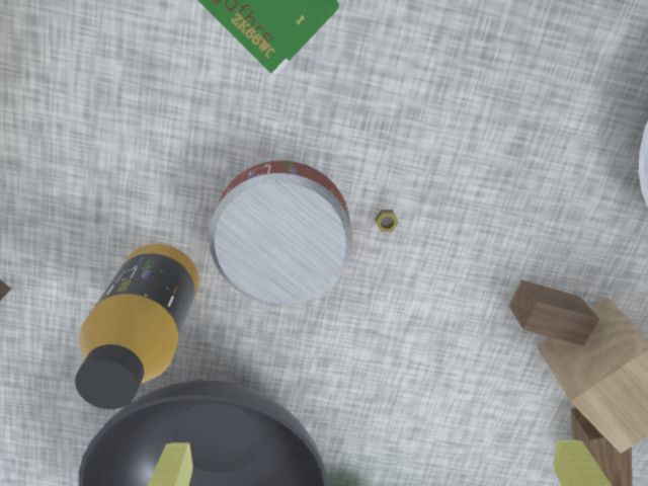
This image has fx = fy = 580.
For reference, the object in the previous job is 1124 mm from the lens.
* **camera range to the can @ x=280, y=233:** 335 mm
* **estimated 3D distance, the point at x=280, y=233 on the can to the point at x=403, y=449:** 220 mm
